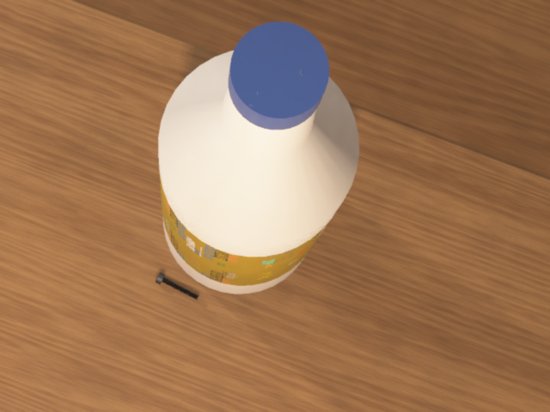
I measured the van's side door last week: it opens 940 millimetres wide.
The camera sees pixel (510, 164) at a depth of 757 millimetres.
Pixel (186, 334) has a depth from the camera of 731 millimetres.
